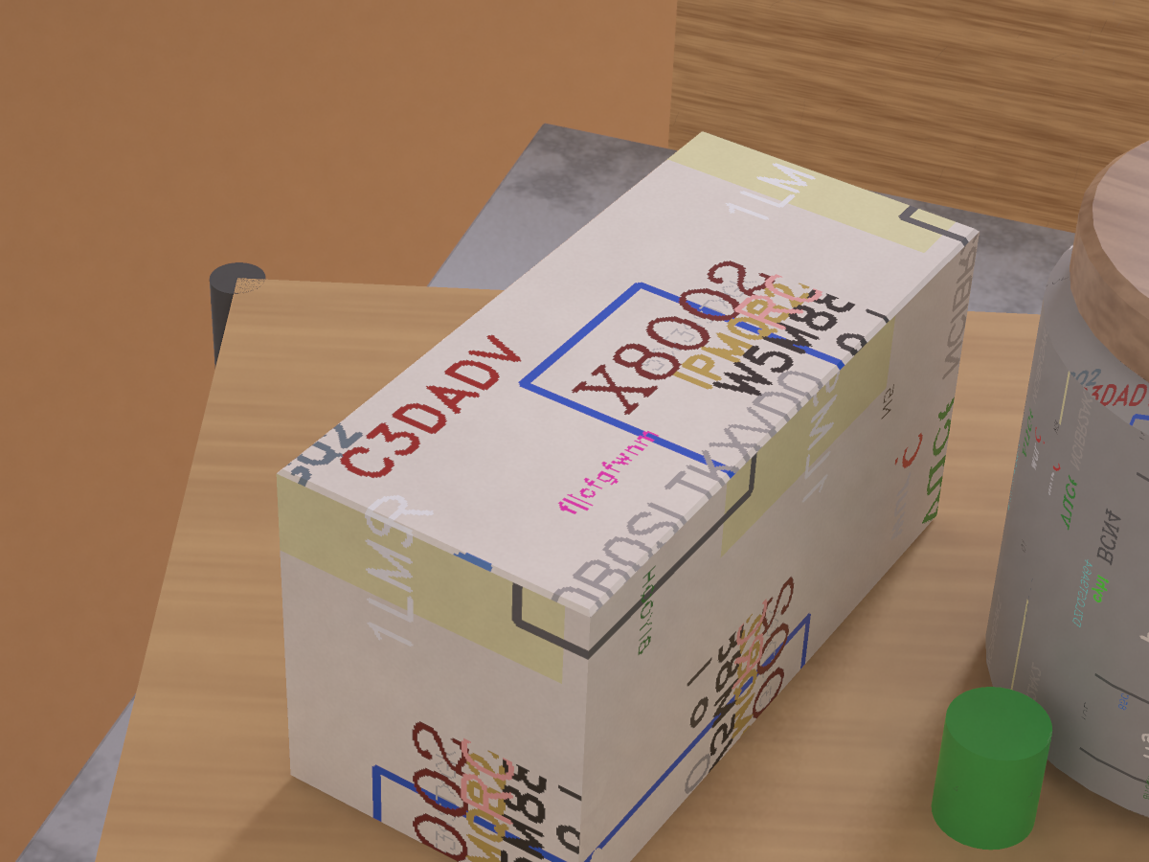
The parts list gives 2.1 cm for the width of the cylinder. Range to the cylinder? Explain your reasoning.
Physical size = 2.1 cm (from the question)
Opposite edges: (939, 758), (1042, 778)
Size in the image = √((1042 − 939)² + (778 − 758)²) = 105 px
Focal length ≈ 2610 px
Depth = focal length × physical size ÷ size in the image = 2610 × 2.1 ÷ 105 = 52.2 cm
